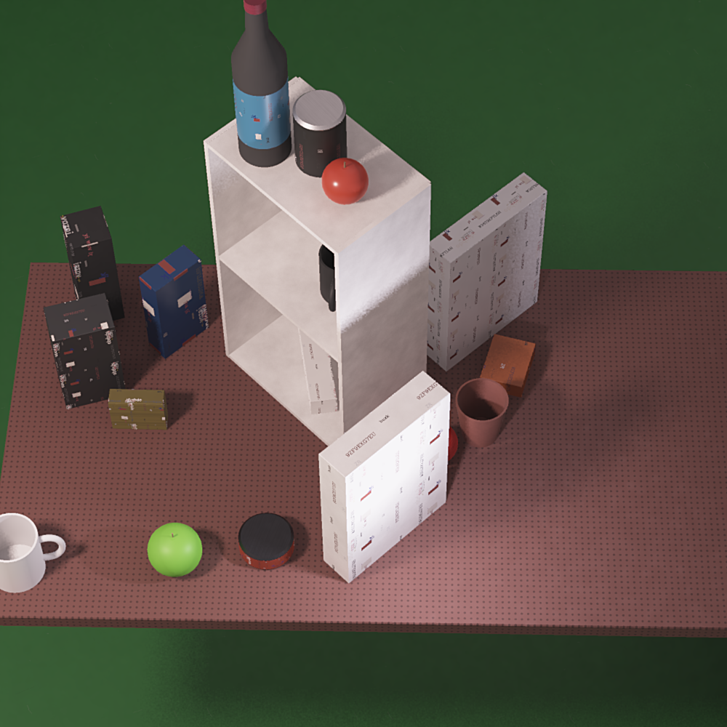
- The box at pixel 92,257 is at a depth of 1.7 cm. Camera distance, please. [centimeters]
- That 1.7 cm doesn't fit this picture. I'd estimate 349 cm.
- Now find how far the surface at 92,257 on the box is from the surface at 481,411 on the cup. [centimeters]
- I'd say 66 cm.
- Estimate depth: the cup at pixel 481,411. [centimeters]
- 350 cm from the camera.
